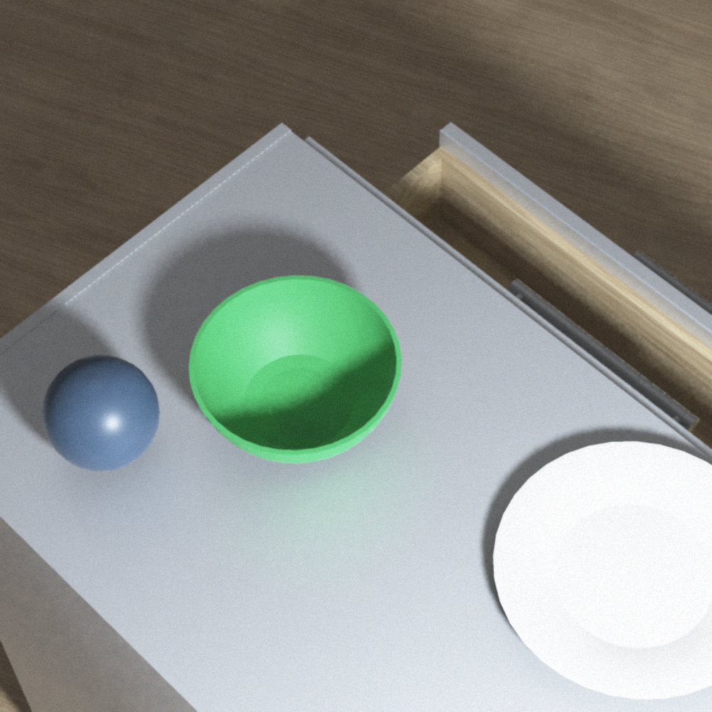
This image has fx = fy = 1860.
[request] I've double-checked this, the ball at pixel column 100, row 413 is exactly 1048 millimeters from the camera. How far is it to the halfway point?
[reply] 524 millimeters
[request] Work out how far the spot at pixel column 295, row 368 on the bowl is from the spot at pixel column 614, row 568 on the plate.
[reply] 228 millimeters
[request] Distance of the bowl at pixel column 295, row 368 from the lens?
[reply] 1131 millimeters
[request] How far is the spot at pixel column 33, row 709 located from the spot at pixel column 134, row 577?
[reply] 480 millimeters
